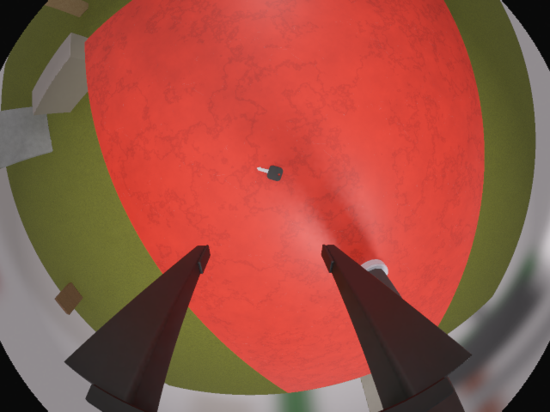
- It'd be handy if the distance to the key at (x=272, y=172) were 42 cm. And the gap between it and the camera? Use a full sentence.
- In camera coordinates, the key at (x=272, y=172) has a depth of 30.8 cm.
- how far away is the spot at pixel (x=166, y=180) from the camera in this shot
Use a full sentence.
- The camera sees the spot at pixel (x=166, y=180) at a depth of 31.1 cm.
